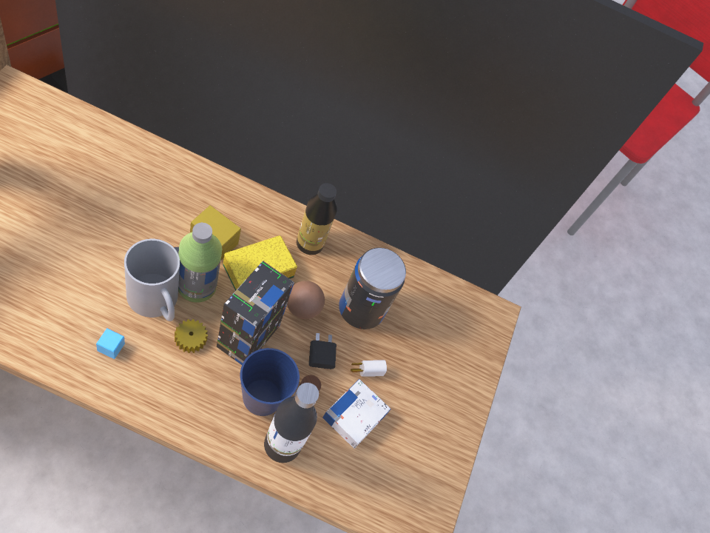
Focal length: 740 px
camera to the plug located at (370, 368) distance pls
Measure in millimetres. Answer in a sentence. Along the camera's viewing axis, the plug located at (370, 368) is 1258 mm out.
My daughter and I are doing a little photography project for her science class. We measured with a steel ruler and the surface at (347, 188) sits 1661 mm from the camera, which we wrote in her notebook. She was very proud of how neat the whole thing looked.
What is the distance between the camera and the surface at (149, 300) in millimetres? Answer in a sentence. Relative to the camera, the surface at (149, 300) sits at a depth of 1192 mm.
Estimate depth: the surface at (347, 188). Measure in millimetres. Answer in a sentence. The range from the camera to the surface at (347, 188) is 1661 mm.
